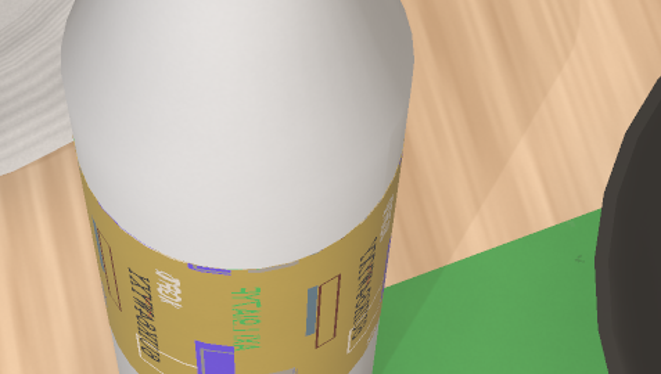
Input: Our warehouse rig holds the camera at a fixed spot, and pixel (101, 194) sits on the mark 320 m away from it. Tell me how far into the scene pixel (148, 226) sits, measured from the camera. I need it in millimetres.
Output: 320 millimetres
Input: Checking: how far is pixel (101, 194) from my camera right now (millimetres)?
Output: About 325 millimetres, going by the photo. Is 320 m a typo?
